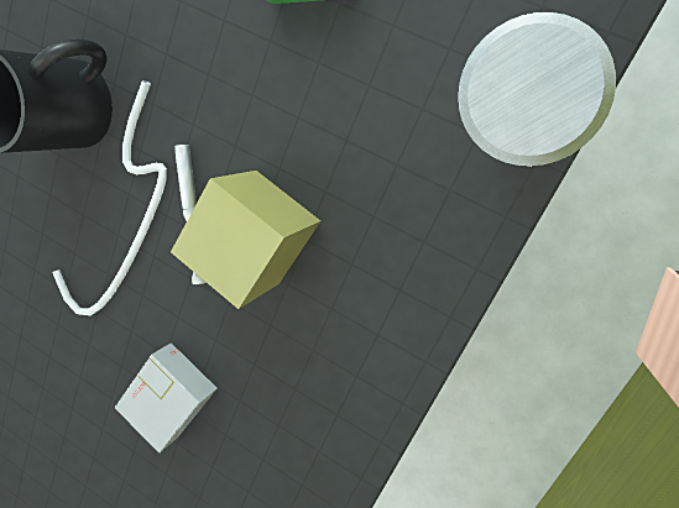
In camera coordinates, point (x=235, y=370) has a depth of 436 millimetres.
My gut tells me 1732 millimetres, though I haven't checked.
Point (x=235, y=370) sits 436 millimetres from the camera.
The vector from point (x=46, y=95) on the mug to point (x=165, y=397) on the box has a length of 238 millimetres.
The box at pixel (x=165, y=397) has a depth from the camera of 432 millimetres.
